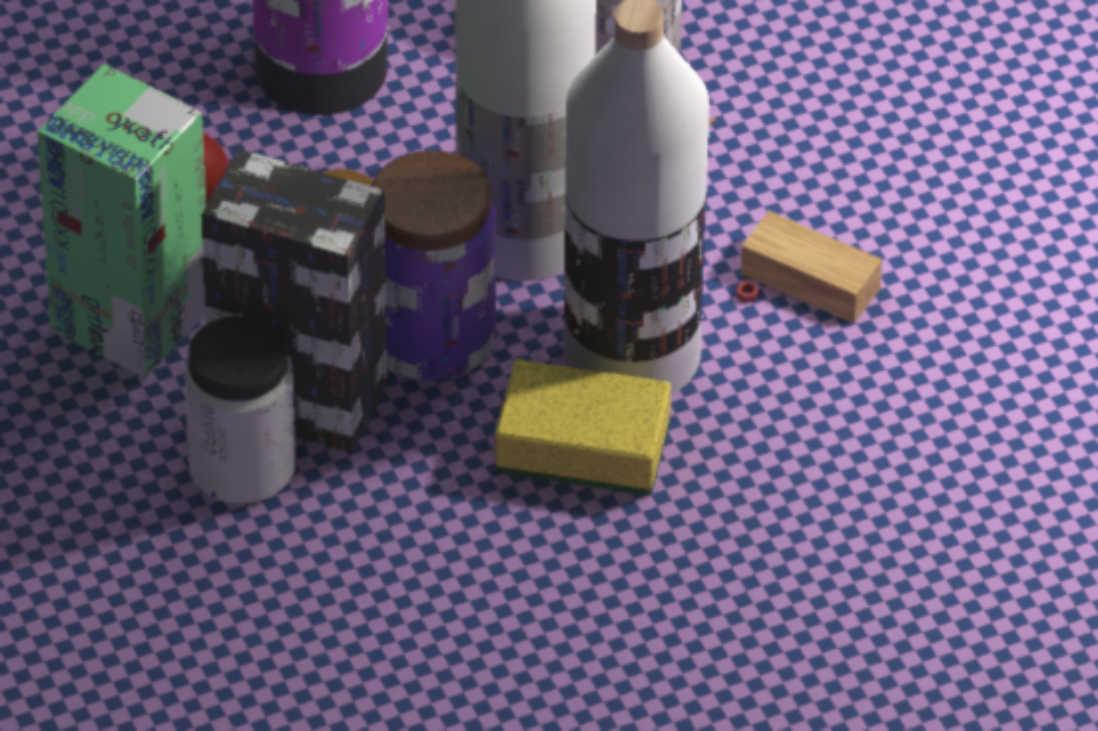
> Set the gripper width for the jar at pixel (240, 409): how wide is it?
Around 0.06 metres
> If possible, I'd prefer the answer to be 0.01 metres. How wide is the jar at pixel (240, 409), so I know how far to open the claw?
Around 0.06 metres
